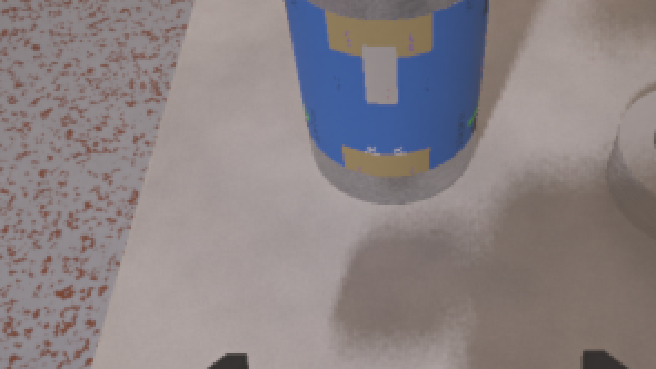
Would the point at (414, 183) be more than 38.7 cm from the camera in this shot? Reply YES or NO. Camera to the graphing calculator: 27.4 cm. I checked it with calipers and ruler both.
NO
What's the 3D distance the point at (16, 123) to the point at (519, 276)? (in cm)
115.6
